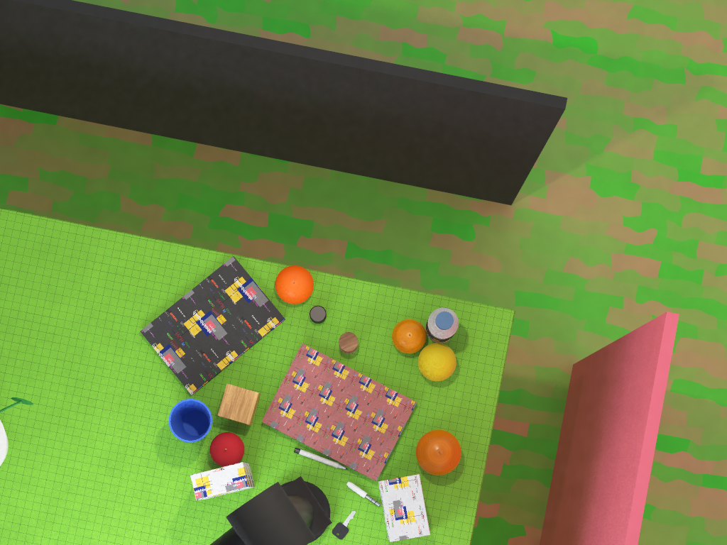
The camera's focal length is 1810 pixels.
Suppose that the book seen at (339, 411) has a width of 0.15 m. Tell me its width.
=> 0.15 m
